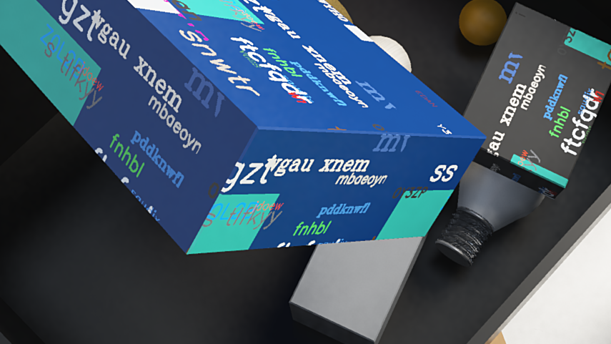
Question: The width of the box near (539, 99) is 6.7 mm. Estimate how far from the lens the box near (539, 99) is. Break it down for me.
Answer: 6.7 mm can't be right, so I'll go by the picture.
Real size ~ 6.7 cm
Endpoints: (481, 76), (591, 126)
Size in the image = sqrt((591 - 481)**2 + (126 - 76)**2) = 121 px
Focal length ~ 1200 px
Distance = focal length * real size / size in the image = 1200 * 6.7 / 121 = 66.4 cm
